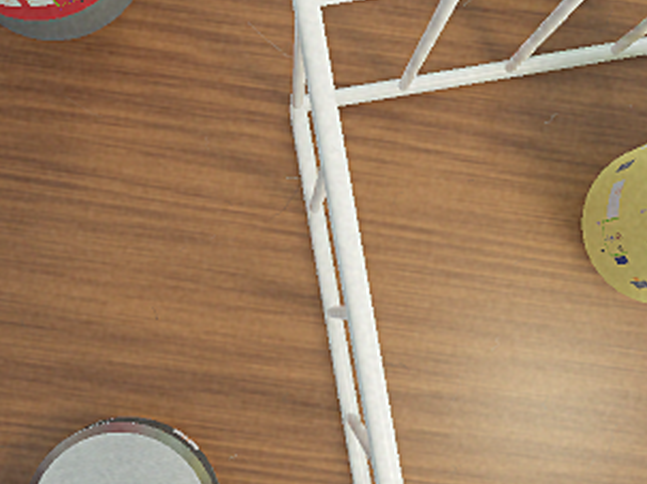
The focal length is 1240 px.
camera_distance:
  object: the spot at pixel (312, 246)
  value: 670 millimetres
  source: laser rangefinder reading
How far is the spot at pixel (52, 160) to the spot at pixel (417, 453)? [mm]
255 millimetres.

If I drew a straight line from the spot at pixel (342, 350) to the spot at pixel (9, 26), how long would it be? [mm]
251 millimetres.

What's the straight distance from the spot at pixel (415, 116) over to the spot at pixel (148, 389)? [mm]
209 millimetres.

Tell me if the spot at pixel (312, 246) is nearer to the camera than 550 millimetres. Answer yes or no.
No.

